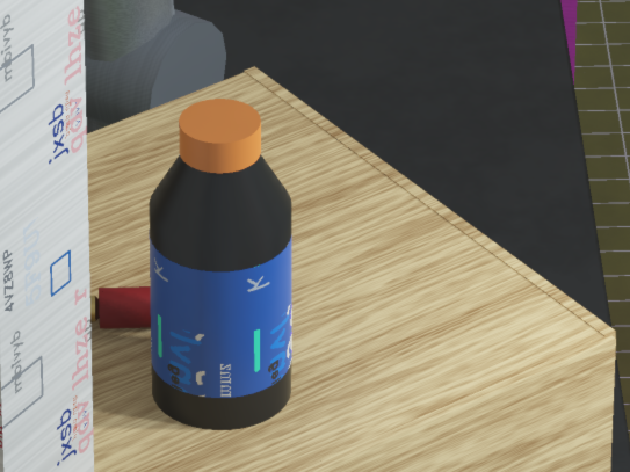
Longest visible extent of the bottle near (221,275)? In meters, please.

0.13 metres

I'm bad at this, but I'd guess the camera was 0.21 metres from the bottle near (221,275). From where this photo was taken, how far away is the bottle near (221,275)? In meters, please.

1.95 metres

